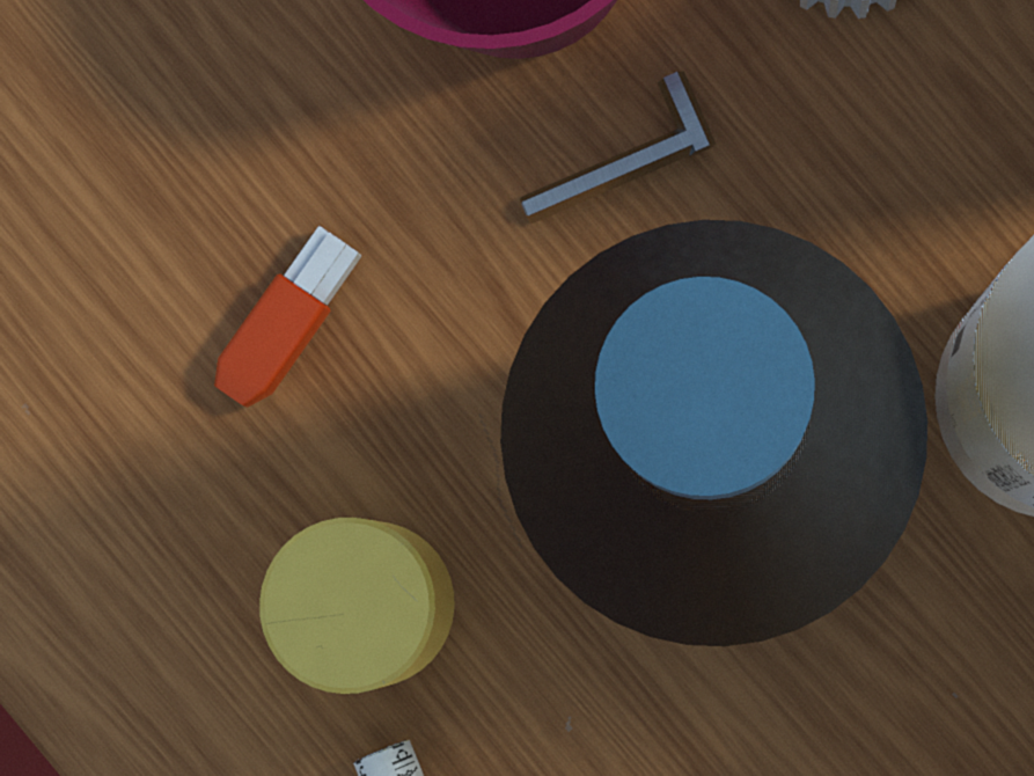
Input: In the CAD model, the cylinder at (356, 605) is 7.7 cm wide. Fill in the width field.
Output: 7.7 cm.
